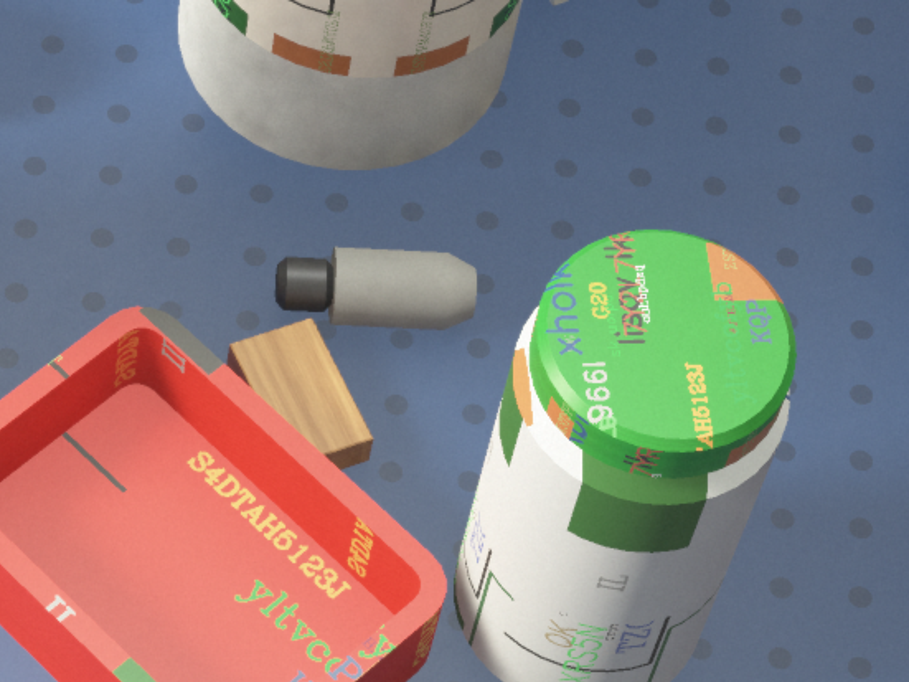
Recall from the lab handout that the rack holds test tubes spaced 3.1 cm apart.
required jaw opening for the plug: 2 cm.
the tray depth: 86 cm.
